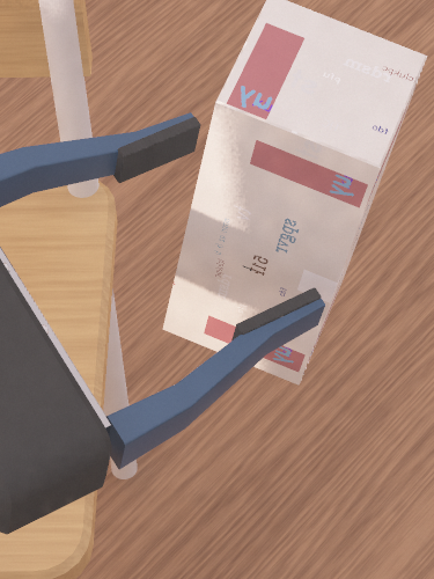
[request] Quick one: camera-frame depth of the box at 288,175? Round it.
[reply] around 0.8 meters
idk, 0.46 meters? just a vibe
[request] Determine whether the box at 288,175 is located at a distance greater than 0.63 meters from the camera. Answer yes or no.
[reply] yes
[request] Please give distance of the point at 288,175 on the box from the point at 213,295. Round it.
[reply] around 0.11 meters
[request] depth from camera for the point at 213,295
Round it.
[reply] around 0.9 meters
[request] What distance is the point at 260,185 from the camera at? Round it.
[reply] around 0.81 meters
